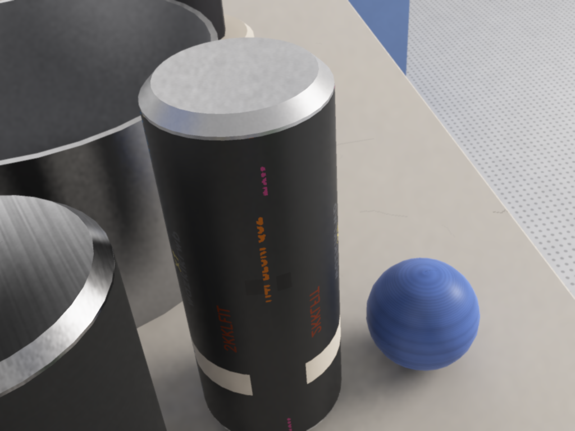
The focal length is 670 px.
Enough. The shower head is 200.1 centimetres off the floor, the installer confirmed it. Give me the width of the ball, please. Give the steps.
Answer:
Depth ≈ 25.0 cm
Endpoints: (373, 339), (473, 289)
Apparent size = √((473 - 373)² + (339 - 289)²) = 112 px
Real size = depth × apparent size / focal length = 25.0 × 112 / 670 = 4.2 cm
